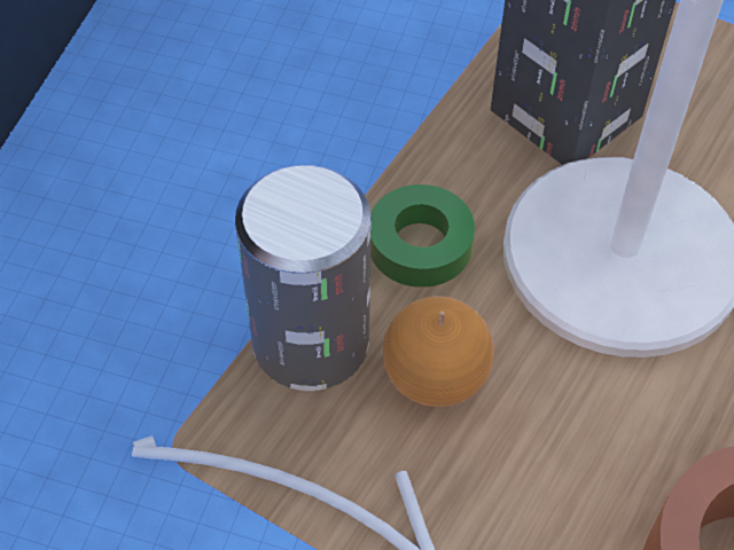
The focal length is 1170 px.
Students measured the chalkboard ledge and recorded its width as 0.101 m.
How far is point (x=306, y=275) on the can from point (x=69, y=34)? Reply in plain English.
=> Measured in 3D, the distance from point (x=306, y=275) on the can to point (x=69, y=34) is 0.348 m.
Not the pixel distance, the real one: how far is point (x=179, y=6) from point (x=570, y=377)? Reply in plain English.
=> Straight-line distance, point (x=179, y=6) to point (x=570, y=377): 0.389 m.
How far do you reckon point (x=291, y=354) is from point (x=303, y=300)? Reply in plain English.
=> As the crow flies, point (x=291, y=354) to point (x=303, y=300) is 0.053 m.
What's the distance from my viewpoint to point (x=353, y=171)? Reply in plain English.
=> Along the camera's viewing axis, point (x=353, y=171) is 0.74 m out.
